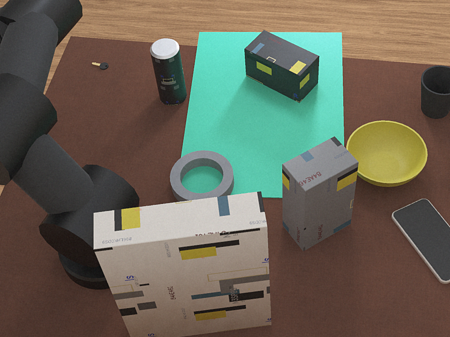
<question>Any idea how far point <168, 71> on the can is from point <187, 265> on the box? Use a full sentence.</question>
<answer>The direct distance between point <168, 71> on the can and point <187, 265> on the box works out to 0.486 metres.</answer>
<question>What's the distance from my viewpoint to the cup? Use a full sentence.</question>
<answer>The cup has a depth from the camera of 1.331 metres.</answer>
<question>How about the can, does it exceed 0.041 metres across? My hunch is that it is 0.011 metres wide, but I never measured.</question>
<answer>Yes.</answer>
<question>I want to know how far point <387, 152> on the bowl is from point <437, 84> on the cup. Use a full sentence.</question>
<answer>The direct distance between point <387, 152> on the bowl and point <437, 84> on the cup works out to 0.169 metres.</answer>
